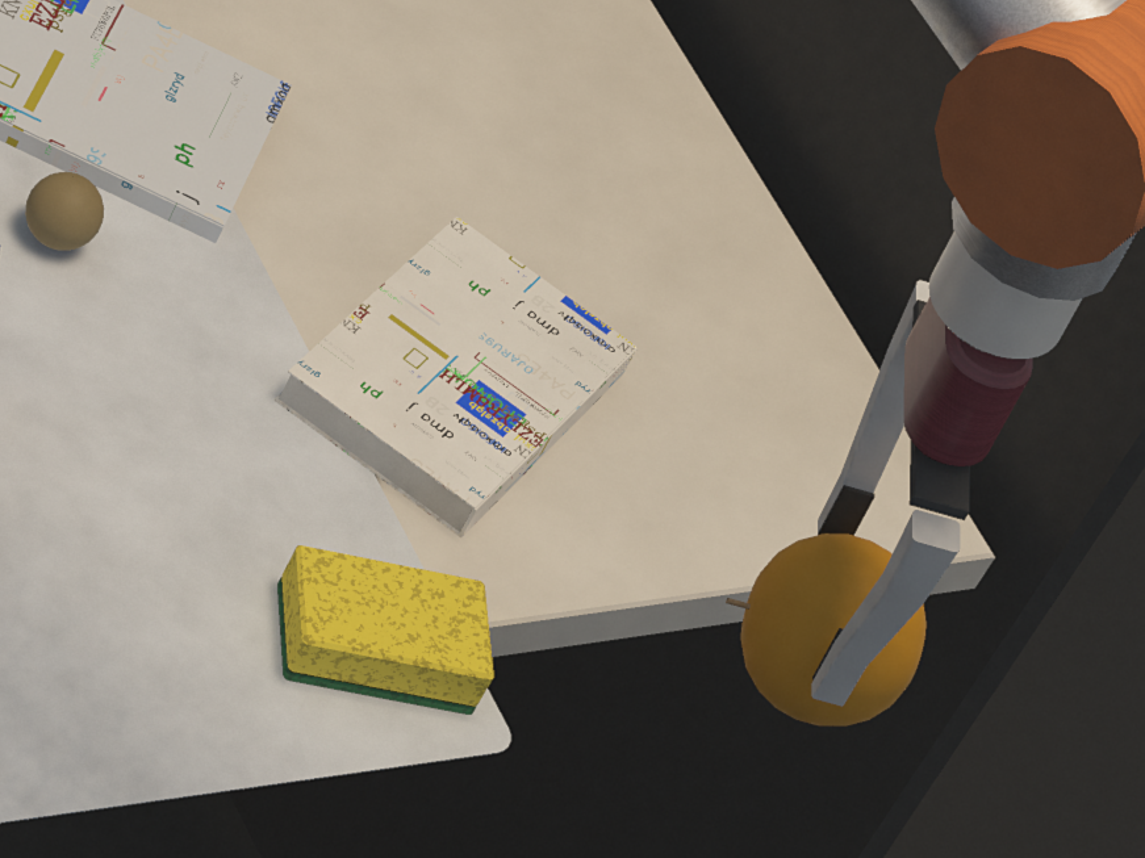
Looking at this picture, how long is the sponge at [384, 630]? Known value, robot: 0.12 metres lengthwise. 0.12 metres
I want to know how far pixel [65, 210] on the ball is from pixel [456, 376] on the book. About 0.25 metres
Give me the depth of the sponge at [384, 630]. About 3 metres
